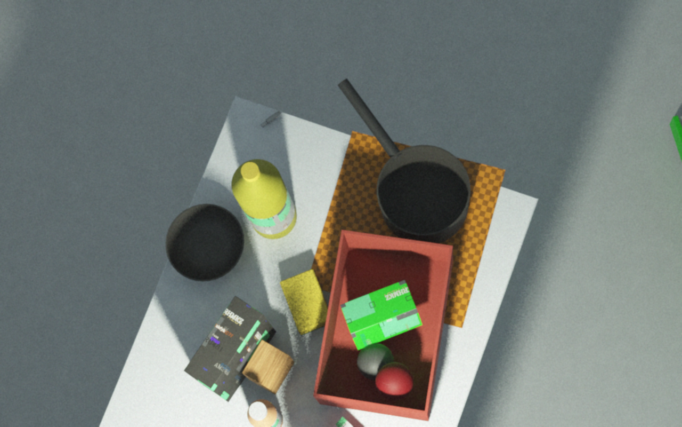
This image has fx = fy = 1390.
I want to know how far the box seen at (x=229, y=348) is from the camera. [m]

2.39 m

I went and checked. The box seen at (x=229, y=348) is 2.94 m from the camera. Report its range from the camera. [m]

2.94 m

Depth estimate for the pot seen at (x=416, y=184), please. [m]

3.23 m

